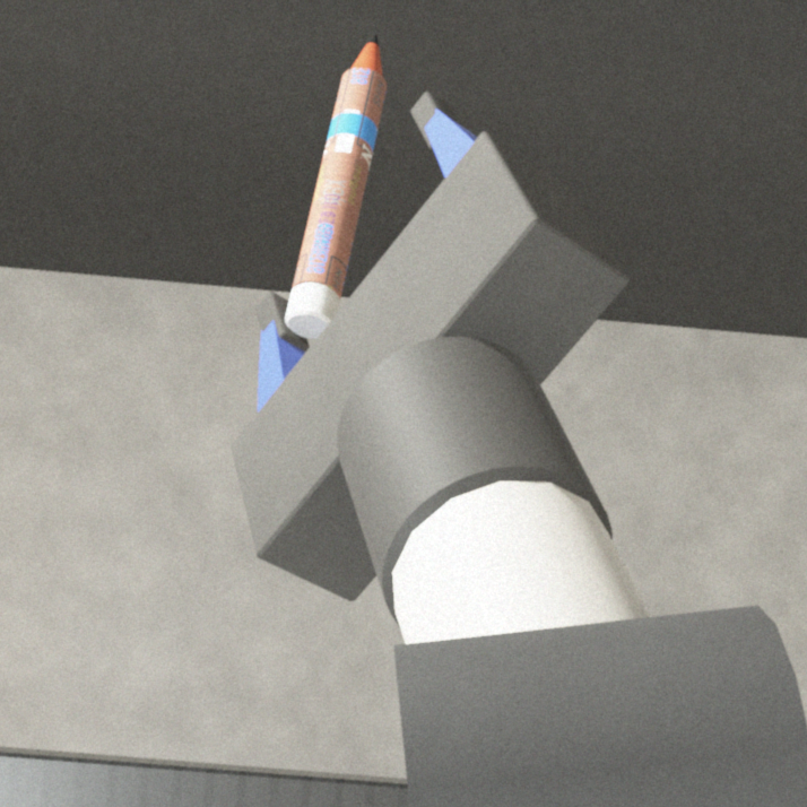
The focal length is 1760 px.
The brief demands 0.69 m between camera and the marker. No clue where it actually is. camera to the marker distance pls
~0.542 m
